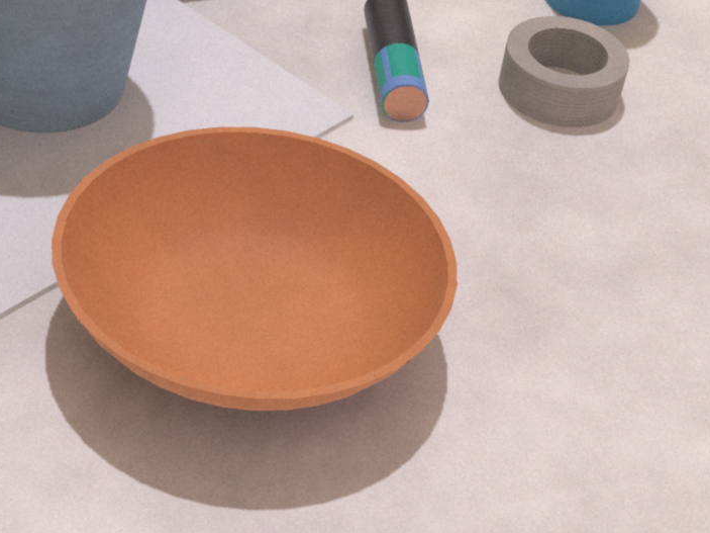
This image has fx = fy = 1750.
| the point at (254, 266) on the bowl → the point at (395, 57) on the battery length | 125 mm |
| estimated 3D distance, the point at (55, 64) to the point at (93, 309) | 110 mm |
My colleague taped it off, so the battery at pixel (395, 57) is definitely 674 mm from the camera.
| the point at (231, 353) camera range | 560 mm |
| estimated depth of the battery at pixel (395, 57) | 674 mm |
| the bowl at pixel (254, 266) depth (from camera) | 592 mm |
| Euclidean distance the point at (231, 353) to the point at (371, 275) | 58 mm |
